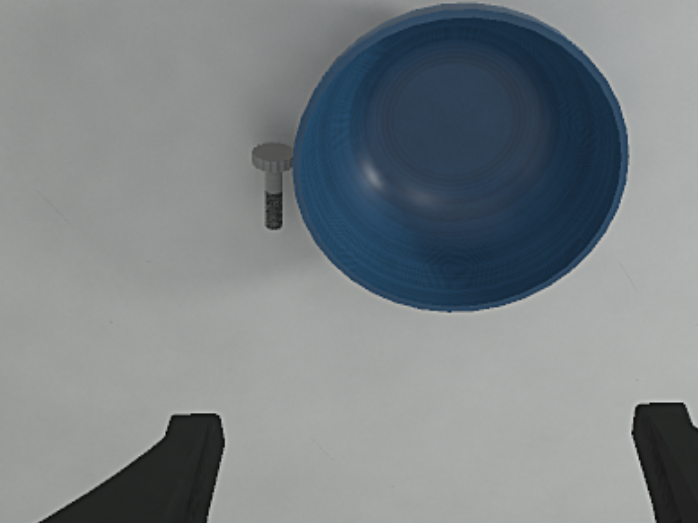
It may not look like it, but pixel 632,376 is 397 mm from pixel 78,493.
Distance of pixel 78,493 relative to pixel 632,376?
397 mm
